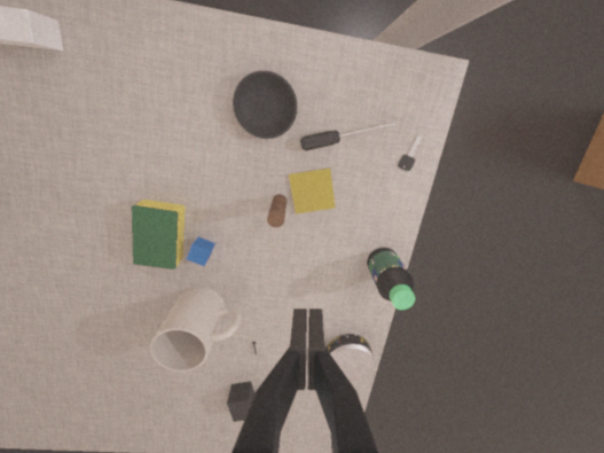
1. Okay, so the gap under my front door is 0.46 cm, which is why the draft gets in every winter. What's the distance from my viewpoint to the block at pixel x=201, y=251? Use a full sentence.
The range from the camera to the block at pixel x=201, y=251 is 44.1 cm.
